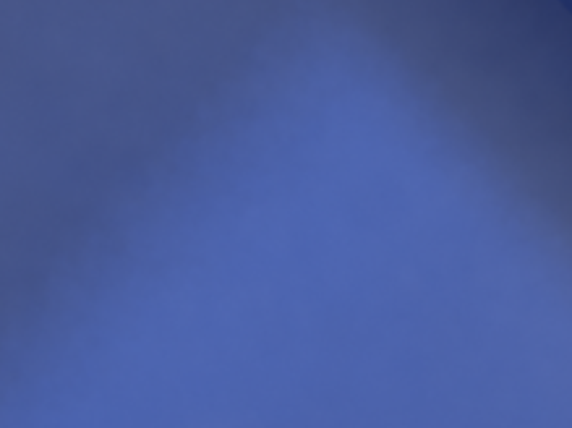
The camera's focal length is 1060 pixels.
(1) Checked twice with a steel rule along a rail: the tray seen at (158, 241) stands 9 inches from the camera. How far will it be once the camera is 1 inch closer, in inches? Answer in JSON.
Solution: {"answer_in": 8}
